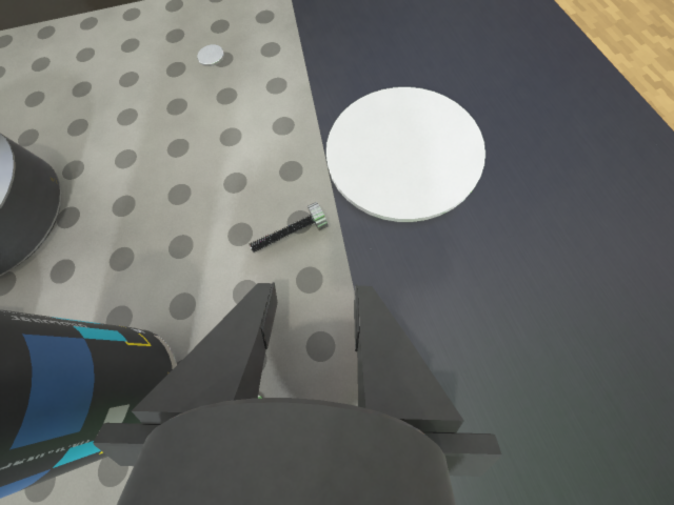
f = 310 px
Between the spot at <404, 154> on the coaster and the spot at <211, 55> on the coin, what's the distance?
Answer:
6 inches
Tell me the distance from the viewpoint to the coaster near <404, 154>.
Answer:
7 inches
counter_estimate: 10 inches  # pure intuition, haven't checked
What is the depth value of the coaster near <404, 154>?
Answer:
7 inches
